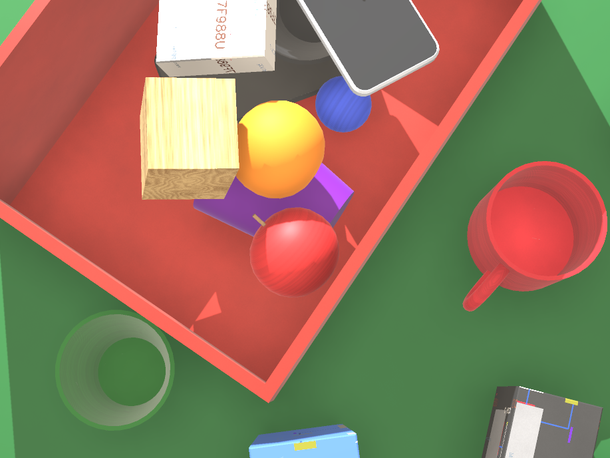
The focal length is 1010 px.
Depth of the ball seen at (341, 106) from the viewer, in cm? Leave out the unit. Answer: 74.6
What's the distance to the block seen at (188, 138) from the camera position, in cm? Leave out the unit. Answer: 61.2
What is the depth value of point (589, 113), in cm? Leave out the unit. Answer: 79.3
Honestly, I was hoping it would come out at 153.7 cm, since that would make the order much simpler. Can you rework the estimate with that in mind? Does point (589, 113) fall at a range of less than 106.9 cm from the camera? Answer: yep
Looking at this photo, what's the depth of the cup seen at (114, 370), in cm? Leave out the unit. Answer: 75.3
